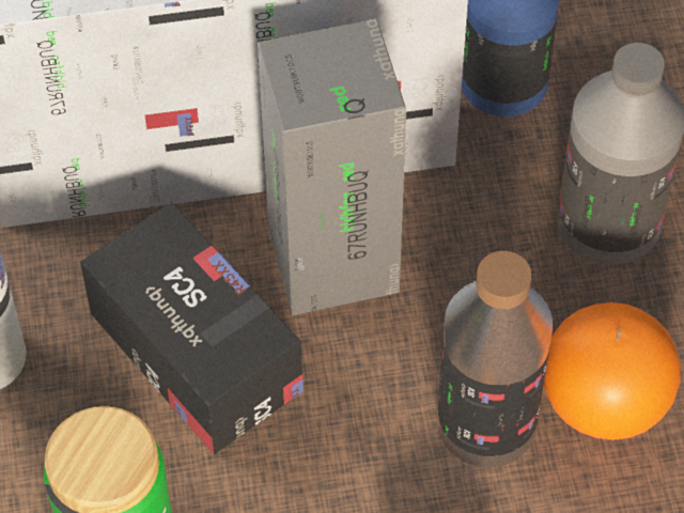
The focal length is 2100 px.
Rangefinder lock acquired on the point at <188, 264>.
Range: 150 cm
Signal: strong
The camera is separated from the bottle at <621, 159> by 147 cm.
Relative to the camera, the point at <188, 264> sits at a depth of 150 cm.
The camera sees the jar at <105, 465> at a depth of 133 cm.
